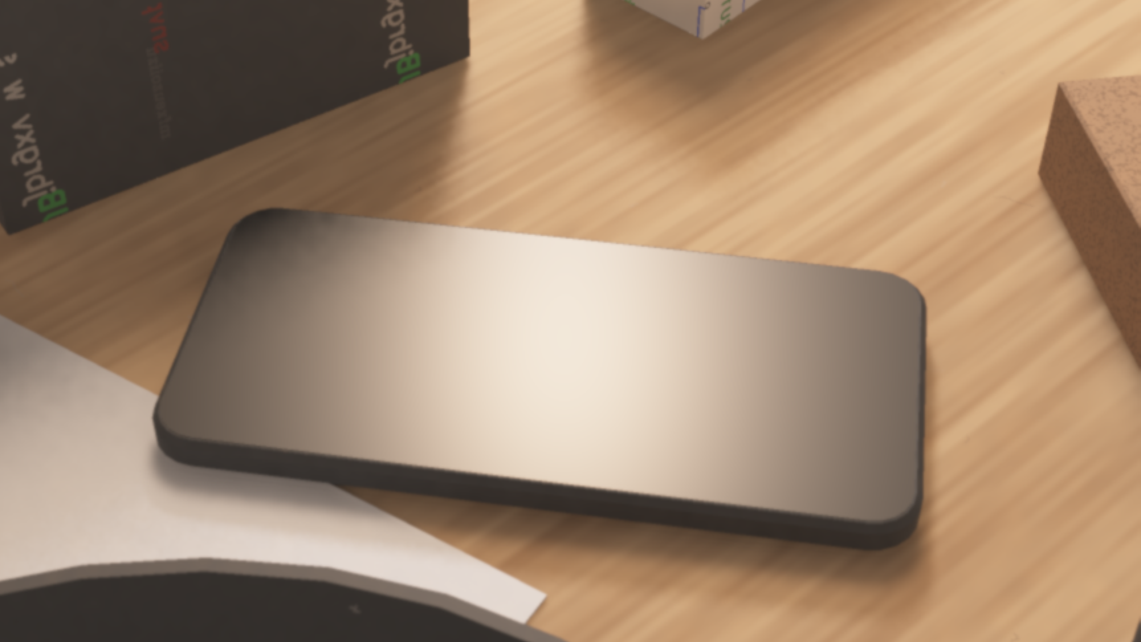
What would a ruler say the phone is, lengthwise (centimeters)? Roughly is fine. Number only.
16
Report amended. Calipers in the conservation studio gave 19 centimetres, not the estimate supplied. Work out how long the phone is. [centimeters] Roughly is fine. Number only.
19
